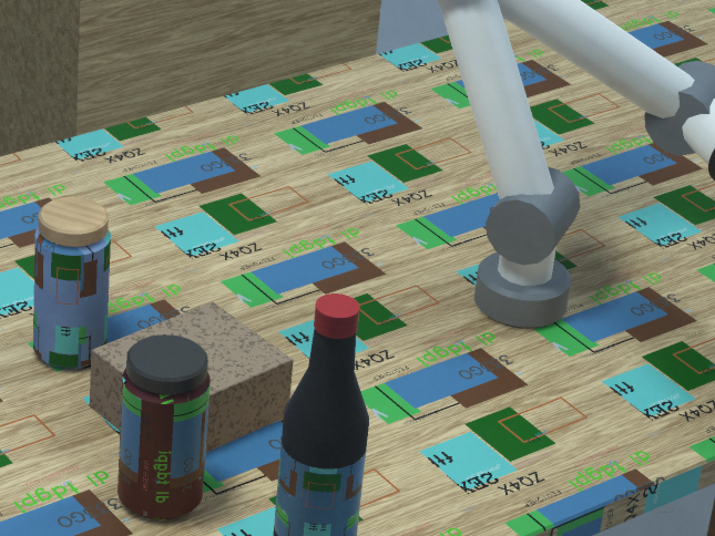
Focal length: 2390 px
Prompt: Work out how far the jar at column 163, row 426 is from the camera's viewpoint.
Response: roughly 1.72 meters

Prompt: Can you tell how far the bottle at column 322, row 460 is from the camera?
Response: roughly 1.65 meters

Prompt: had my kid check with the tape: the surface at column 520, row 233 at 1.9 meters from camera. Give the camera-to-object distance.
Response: 1.9 meters

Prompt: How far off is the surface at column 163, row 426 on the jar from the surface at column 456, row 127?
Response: roughly 0.66 meters

